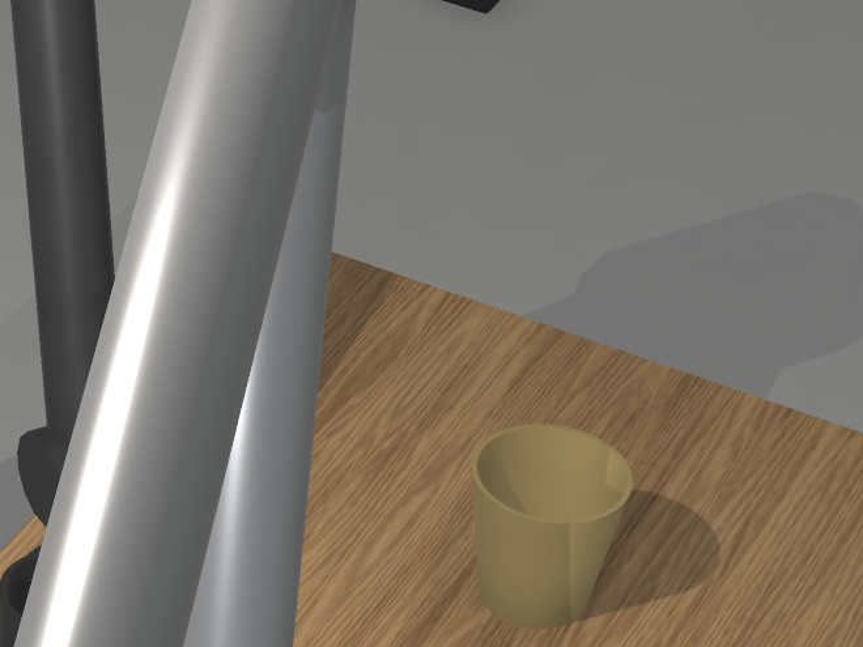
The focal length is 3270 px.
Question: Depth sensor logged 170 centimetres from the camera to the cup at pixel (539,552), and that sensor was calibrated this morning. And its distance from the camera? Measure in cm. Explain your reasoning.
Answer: Depth = 170.0 cm (as stated)
So the depth is 170.0 cm.
